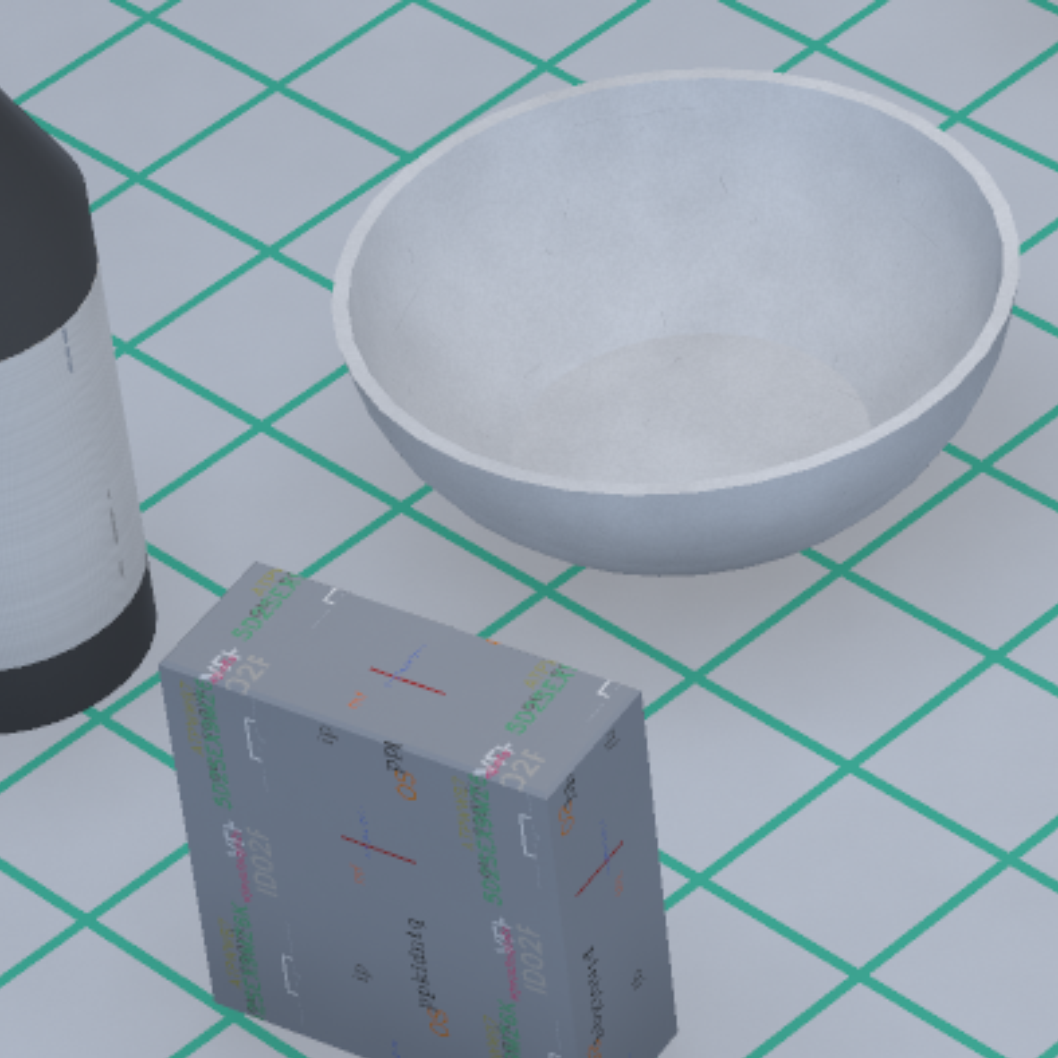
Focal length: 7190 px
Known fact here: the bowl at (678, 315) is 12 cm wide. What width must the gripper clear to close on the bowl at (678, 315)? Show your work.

Physical span ≈ 12.0 cm (from the question)
There's nothing to calculate: the width is 12.0 cm.
